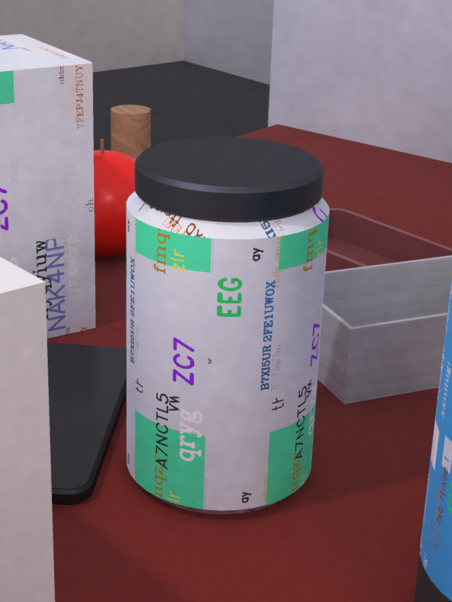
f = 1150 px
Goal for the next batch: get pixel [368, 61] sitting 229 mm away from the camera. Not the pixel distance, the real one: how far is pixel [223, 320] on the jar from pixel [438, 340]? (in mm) Approx. 193 mm
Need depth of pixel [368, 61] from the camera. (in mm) Approx. 1082 mm
